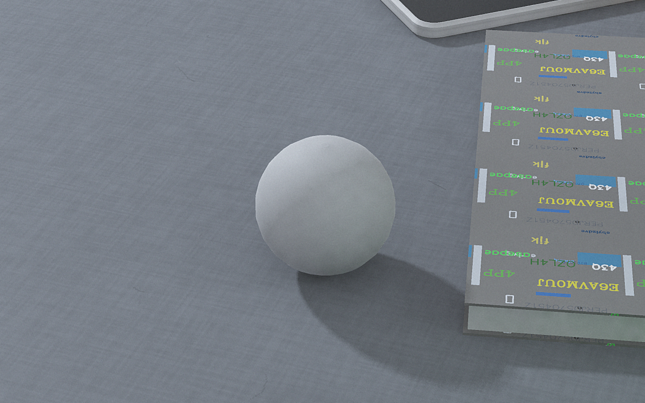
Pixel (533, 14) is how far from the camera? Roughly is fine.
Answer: 69 cm
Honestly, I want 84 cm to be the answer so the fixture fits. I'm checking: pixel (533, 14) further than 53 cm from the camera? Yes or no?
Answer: yes
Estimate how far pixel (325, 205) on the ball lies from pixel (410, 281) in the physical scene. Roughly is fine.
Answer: 5 cm
